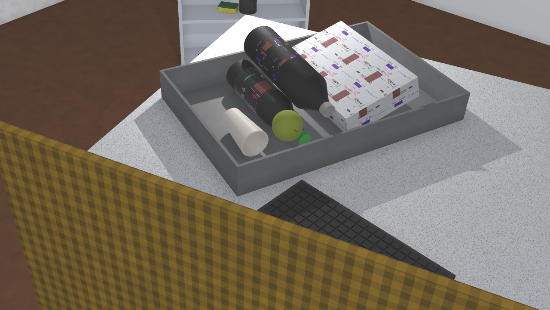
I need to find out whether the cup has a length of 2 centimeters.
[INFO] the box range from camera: 149 centimeters
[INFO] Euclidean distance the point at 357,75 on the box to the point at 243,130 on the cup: 32 centimeters
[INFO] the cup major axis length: 12 centimeters
